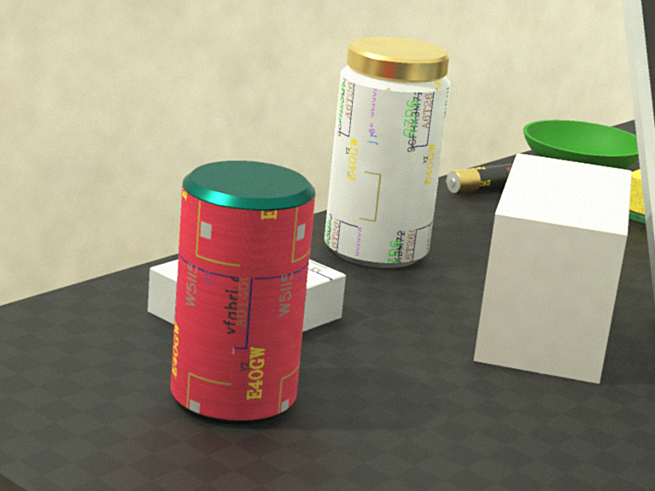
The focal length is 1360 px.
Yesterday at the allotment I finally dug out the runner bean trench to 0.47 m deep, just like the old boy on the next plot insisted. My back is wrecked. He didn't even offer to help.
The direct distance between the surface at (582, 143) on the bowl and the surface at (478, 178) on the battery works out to 0.174 m.
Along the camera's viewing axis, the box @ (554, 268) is 0.754 m out.
